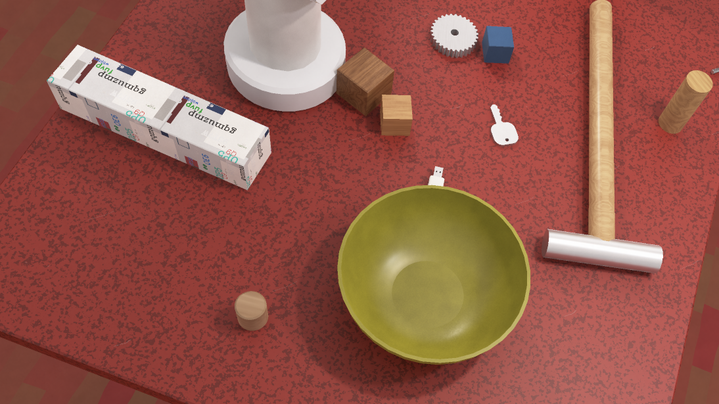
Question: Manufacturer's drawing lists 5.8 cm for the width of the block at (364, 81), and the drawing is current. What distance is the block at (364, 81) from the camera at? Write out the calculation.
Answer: Physical size ≈ 5.8 cm (your figure)
Edge pixels: (343, 64), (381, 94)
Apparent size = √((381 - 343)² + (94 - 64)²) = 48 px
Focal length ≈ 770 px
Depth = focal length × physical size / apparent size = 770 × 5.8 / 48 = 93.0 cm
